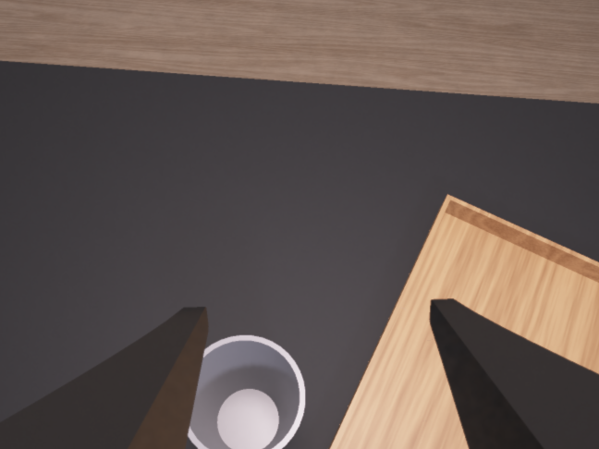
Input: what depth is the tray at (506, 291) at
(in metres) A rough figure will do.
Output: ~0.42 m.
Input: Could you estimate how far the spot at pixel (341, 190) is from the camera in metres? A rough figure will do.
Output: ~0.47 m.
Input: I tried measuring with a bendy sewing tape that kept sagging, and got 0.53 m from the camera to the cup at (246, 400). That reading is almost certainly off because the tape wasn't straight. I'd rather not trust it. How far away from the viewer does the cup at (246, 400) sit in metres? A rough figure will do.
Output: ~0.37 m.
